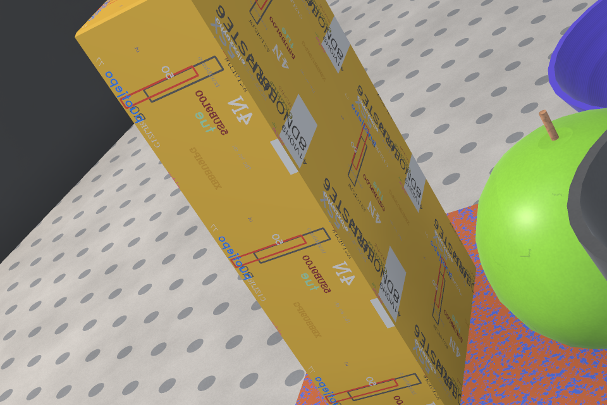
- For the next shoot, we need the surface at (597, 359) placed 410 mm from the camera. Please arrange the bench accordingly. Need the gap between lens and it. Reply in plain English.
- Seen from the camera, the surface at (597, 359) lies at a depth of 337 mm.
